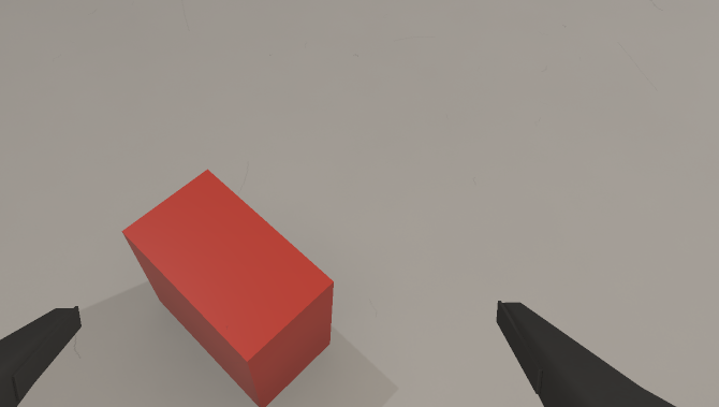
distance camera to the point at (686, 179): 0.258 m
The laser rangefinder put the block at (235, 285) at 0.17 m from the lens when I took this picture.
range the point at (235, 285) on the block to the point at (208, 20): 0.193 m
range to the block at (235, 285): 0.17 m
